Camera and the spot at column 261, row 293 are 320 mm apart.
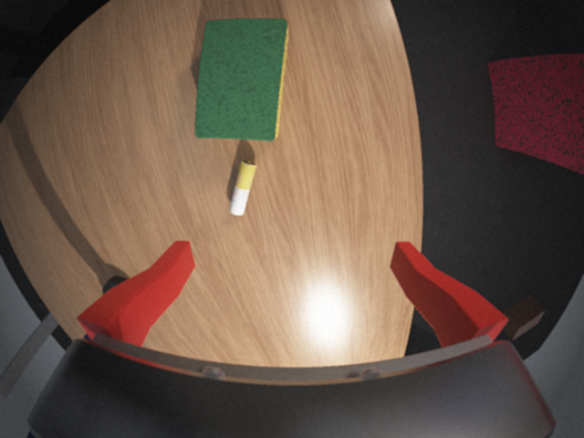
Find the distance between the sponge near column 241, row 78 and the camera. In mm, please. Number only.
171
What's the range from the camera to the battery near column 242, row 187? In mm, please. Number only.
240
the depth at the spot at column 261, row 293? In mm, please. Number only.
320
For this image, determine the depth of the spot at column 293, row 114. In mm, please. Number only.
225
